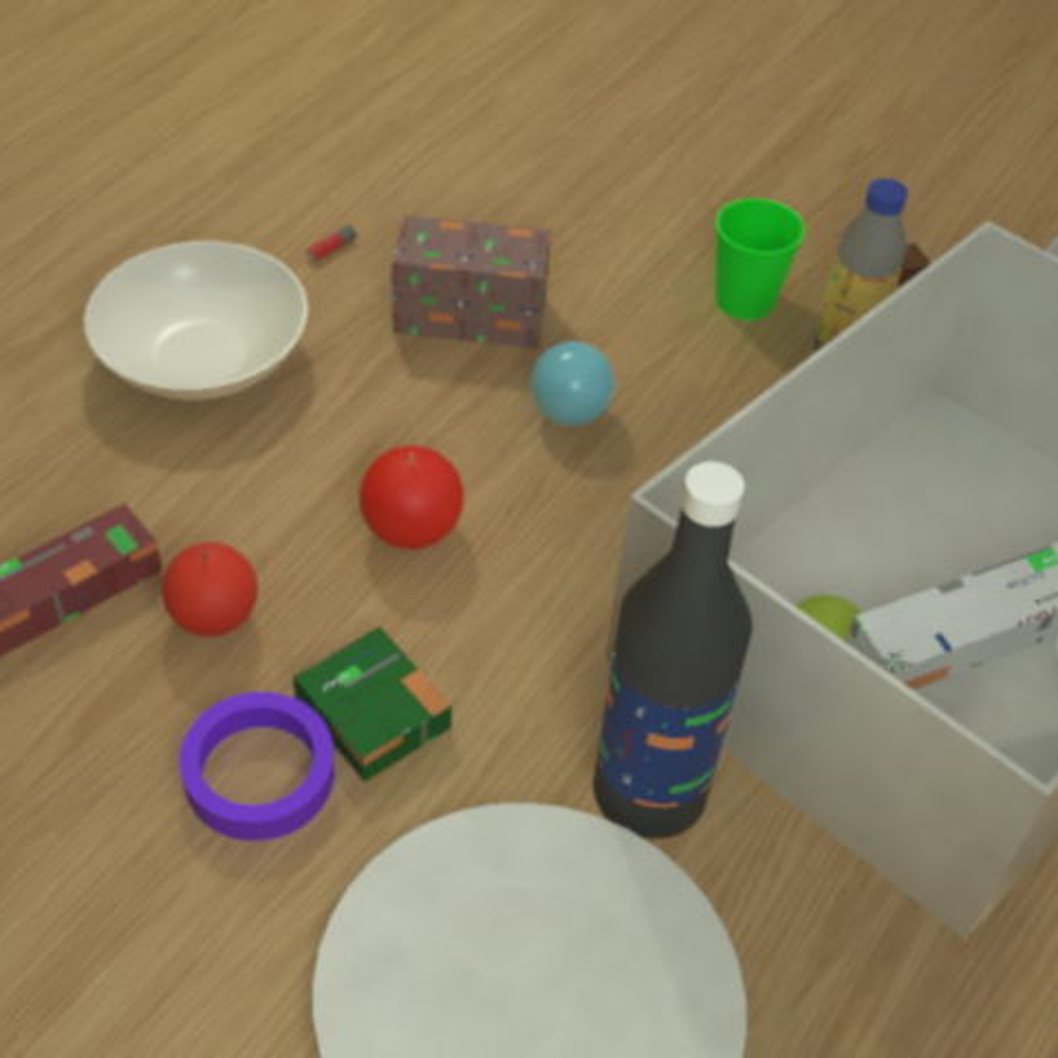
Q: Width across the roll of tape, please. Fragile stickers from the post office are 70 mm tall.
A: 97 mm.
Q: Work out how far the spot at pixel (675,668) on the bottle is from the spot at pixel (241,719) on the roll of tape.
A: 327 mm.
